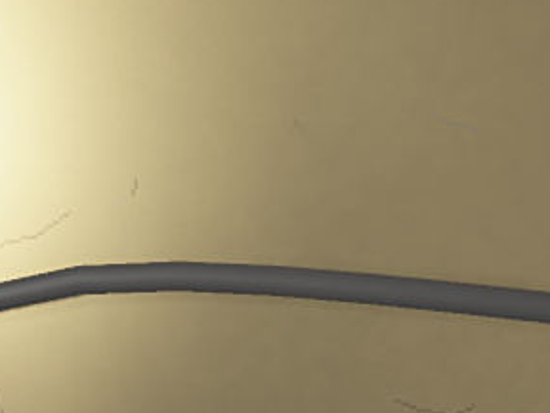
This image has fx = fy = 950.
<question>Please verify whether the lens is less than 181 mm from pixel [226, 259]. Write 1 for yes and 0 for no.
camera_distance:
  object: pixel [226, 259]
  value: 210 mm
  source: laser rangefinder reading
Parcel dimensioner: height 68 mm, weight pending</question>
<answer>0</answer>
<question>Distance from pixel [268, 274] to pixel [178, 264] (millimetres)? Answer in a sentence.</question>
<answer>From pixel [178, 264] to pixel [268, 274] it is 19 mm.</answer>
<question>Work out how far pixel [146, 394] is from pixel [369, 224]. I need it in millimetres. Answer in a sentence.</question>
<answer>The vector from pixel [146, 394] to pixel [369, 224] has a length of 61 mm.</answer>
